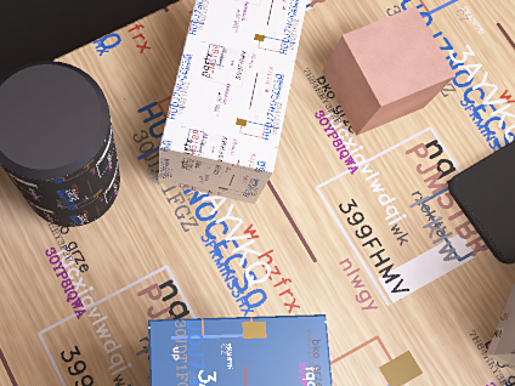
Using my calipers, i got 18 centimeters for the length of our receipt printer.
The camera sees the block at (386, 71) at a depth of 43.1 centimeters.
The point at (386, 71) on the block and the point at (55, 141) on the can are 22.2 centimeters apart.
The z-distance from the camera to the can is 34.6 centimeters.
